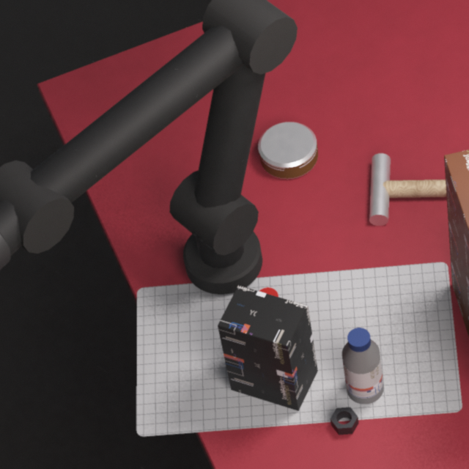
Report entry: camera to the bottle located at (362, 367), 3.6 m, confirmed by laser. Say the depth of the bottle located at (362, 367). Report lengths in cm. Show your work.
Depth = 360.0 cm (your figure)
There's nothing to calculate: the depth is 360.0 cm.
